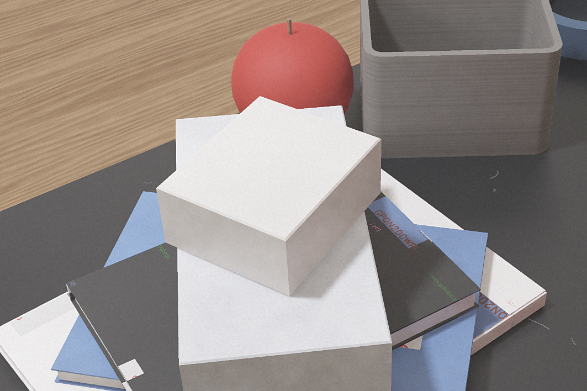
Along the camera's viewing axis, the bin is 24.6 in out.
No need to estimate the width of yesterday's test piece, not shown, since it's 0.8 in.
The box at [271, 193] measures 3.1 in across.
